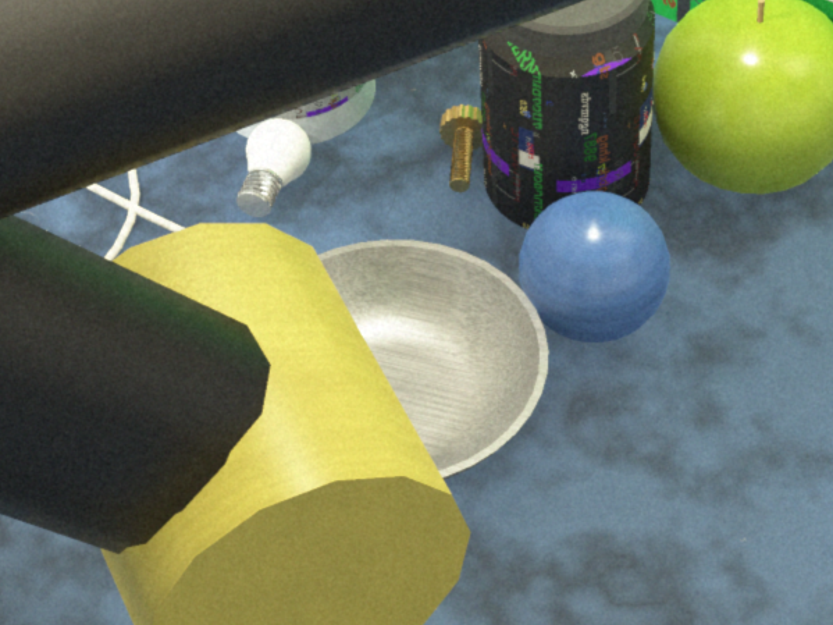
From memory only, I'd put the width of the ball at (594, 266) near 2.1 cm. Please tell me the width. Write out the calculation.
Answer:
Depth: about 87.8 cm
Edges: (519, 266), (669, 266)
Span in the image = 669 - 519 = 150 px
Focal length: about 2470 px
Actual span = depth * span in the image / focal length = 87.8 * 150 / 2470 = 5.3 cm
